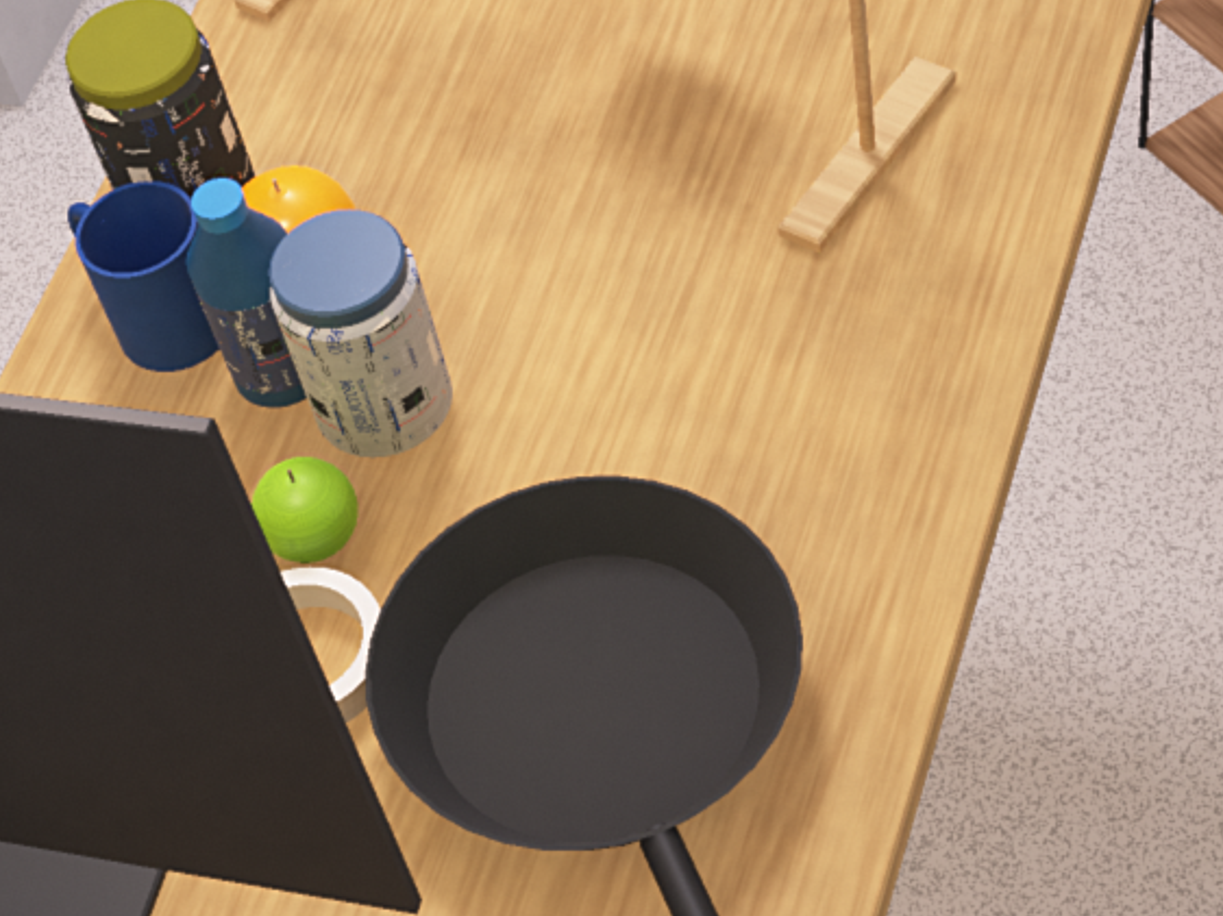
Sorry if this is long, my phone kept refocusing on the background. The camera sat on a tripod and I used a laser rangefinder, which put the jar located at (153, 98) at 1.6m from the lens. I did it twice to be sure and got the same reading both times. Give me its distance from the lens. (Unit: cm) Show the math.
Depth ≈ 160.0 cm (your figure)
Answer: 160.0 cm
